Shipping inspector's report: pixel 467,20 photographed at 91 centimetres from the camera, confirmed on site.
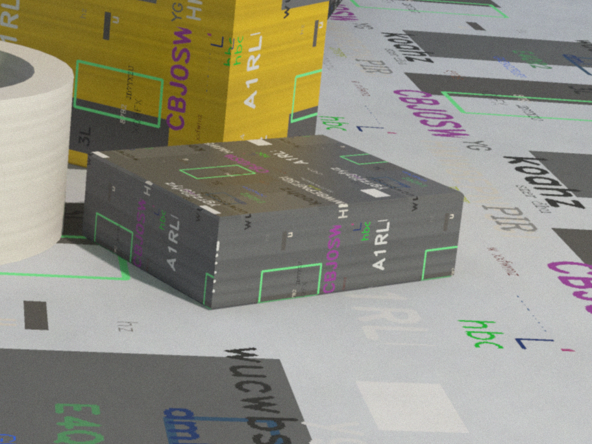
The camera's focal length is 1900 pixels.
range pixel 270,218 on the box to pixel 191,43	10.2 centimetres
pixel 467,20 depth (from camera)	91 centimetres
